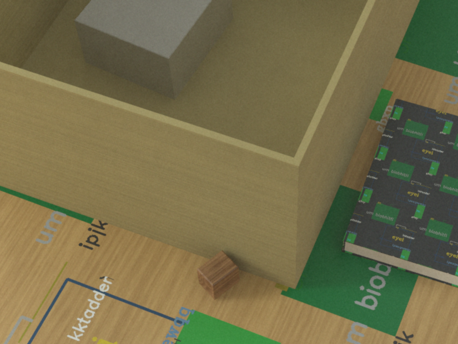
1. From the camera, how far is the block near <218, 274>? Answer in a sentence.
Relative to the camera, the block near <218, 274> sits at a depth of 0.929 metres.
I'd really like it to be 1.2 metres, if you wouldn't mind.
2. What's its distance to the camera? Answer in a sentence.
Seen from the camera, the block near <218, 274> lies at a depth of 0.929 metres.
